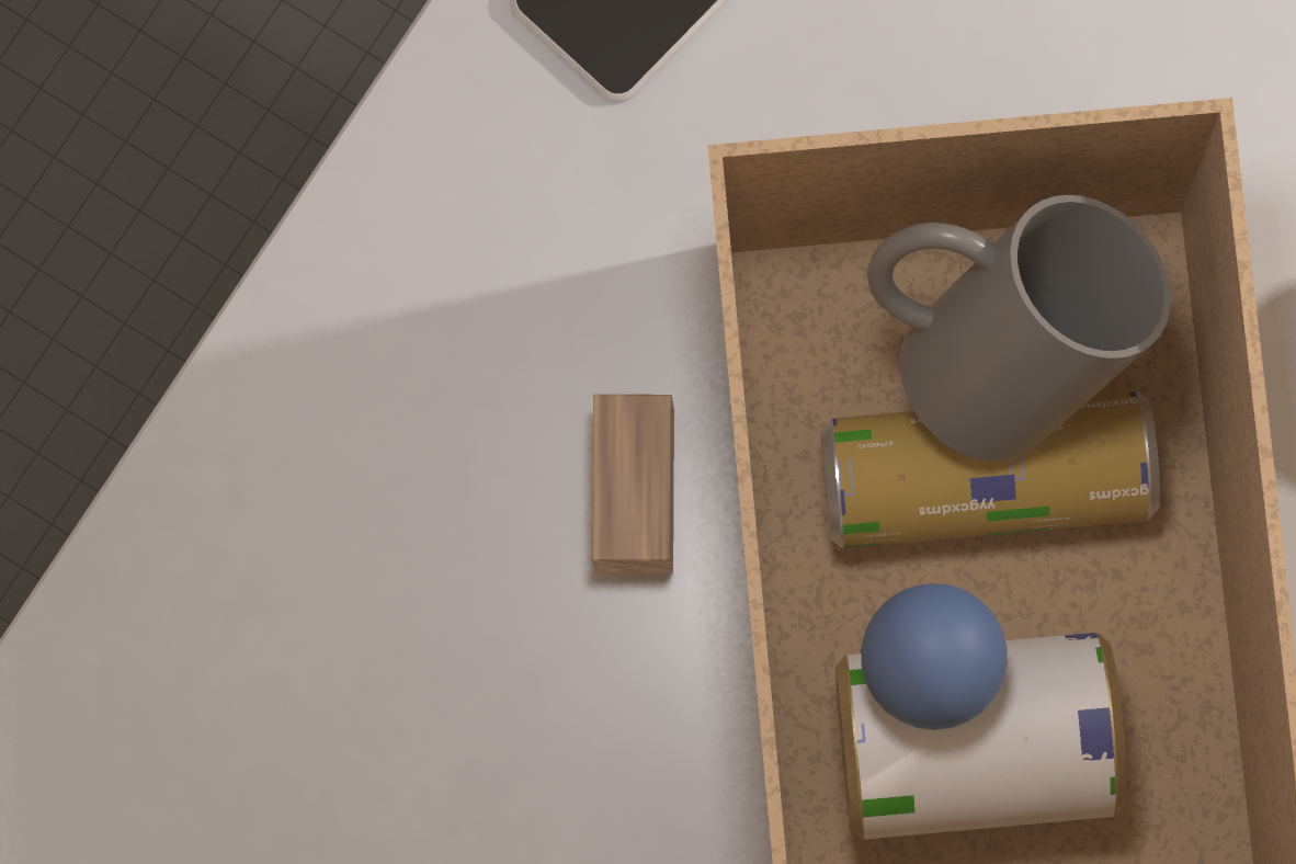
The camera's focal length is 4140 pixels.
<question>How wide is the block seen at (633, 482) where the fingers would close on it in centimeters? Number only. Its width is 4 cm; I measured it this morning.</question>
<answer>4</answer>
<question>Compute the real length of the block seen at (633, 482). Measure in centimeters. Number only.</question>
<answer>9</answer>
